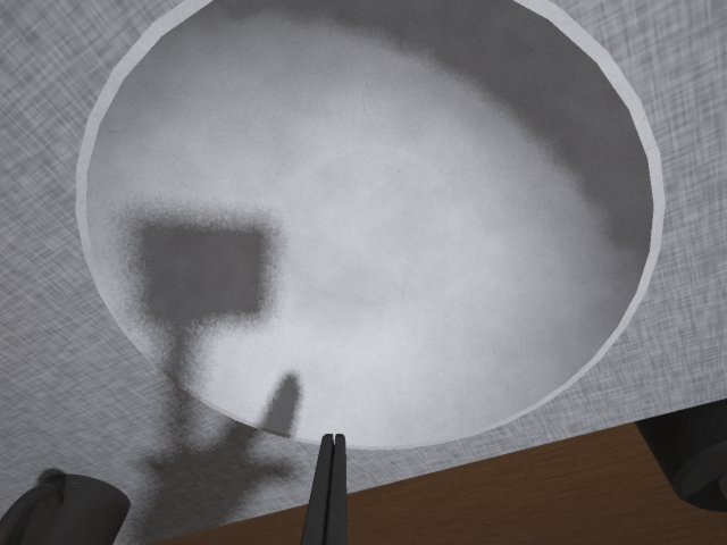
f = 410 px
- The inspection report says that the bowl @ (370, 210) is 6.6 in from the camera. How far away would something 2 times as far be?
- 13.2 in.
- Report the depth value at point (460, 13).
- 4.1 in.
